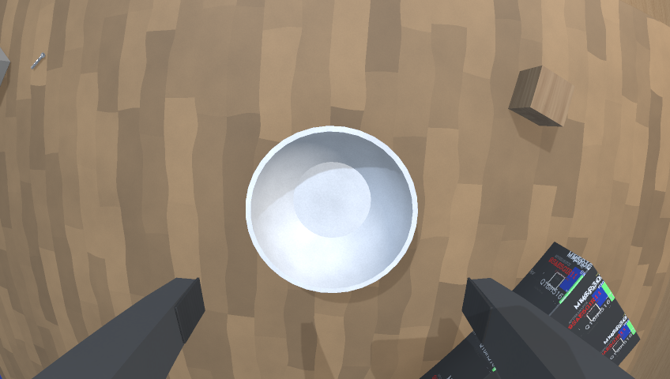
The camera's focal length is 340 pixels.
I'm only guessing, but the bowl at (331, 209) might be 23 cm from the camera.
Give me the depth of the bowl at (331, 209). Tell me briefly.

22.2 cm from the camera.

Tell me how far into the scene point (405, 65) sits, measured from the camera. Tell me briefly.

Estimated at 20.8 cm.

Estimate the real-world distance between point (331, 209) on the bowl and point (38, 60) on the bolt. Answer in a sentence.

It's about 28.7 cm.

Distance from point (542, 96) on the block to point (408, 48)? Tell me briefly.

Just about 9.4 cm.

